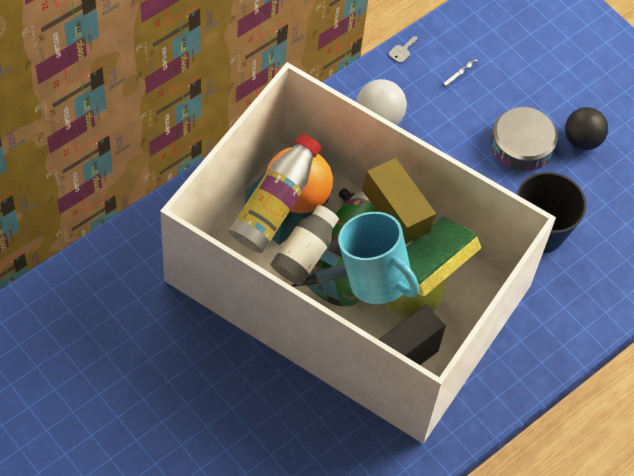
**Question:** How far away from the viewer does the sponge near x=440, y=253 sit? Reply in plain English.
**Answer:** 1.85 meters.

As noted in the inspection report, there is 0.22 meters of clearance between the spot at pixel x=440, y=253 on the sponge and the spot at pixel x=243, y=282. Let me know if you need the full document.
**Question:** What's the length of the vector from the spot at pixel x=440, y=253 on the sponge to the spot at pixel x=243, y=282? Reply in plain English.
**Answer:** Based on your figure, 0.22 meters.

